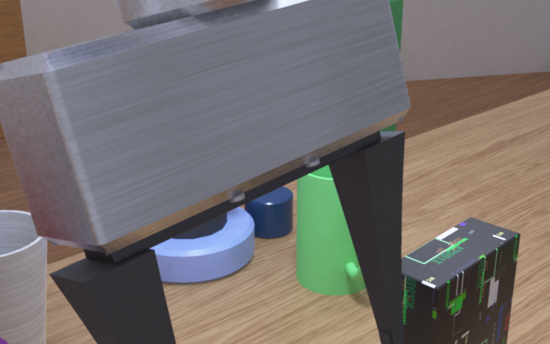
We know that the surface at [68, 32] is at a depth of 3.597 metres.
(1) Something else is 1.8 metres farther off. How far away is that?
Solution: It works out to 5.397 metres.
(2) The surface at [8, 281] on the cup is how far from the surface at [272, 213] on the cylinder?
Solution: 0.306 metres
